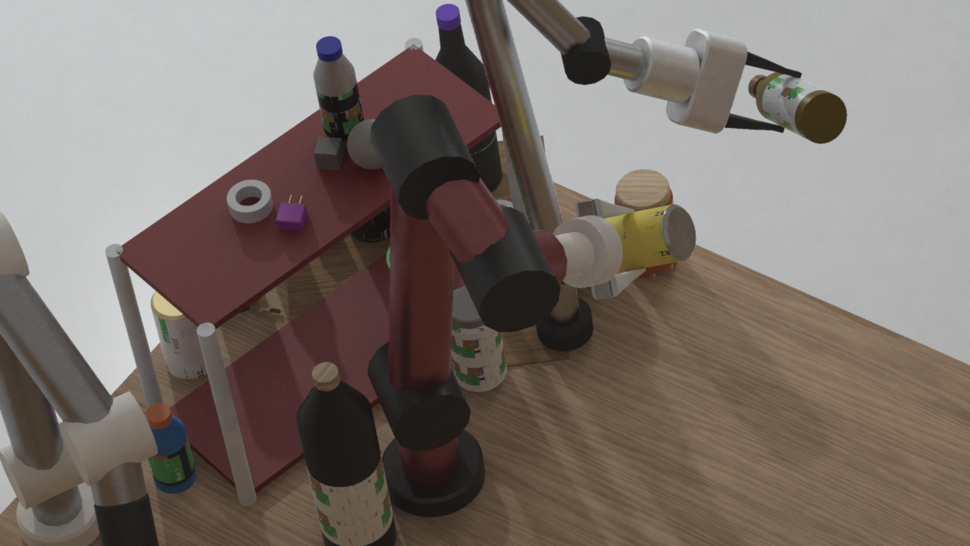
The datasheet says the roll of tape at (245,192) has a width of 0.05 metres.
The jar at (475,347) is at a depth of 4.3 metres.
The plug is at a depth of 4.15 metres.
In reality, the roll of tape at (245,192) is 0.05 metres wide.
